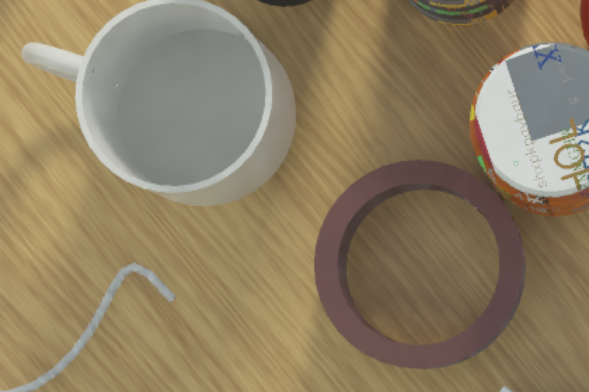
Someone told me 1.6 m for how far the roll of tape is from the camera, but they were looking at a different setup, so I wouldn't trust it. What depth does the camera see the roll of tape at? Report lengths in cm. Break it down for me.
True size ≈ 9.9 cm
Opposite edges: (345, 191), (494, 339)
Size in the image = sqrt((494 - 345)^2 + (339 - 191)^2) = 210 px
Focal length ≈ 3030 px
Distance = focal length * true size / size in the image = 3030 * 9.9 / 210 = 142.8 cm
